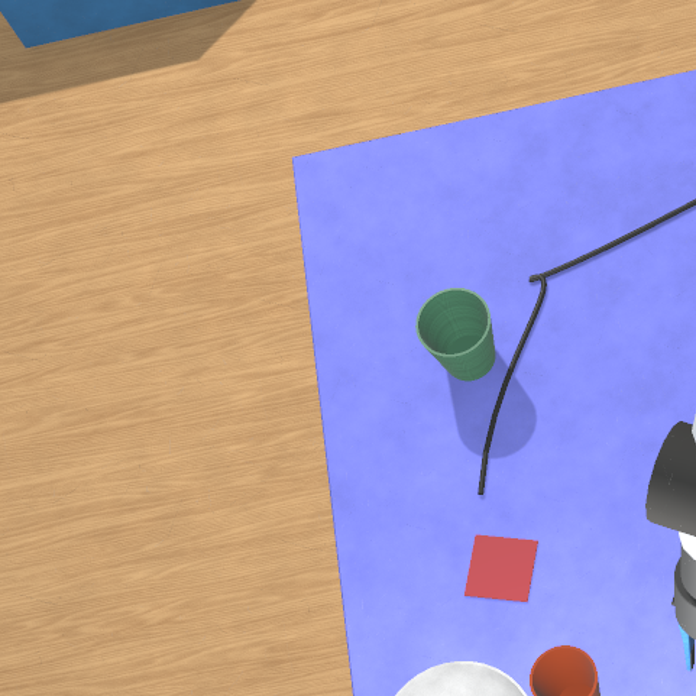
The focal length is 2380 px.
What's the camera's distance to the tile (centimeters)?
260
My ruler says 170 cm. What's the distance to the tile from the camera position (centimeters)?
170
